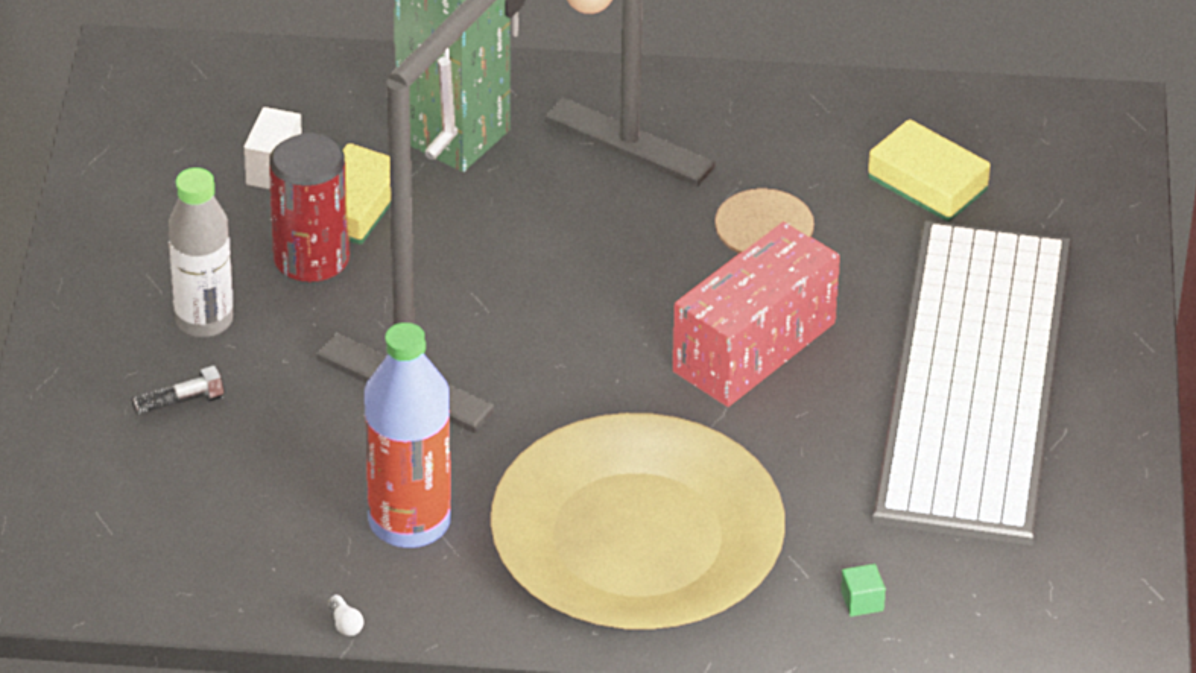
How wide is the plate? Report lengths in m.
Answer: Roughly 0.24 m
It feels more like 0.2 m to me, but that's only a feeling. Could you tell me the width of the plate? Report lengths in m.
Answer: Roughly 0.24 m
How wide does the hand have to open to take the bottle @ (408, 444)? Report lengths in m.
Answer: Roughly 0.07 m
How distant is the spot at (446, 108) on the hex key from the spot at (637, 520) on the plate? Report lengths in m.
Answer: Roughly 0.37 m
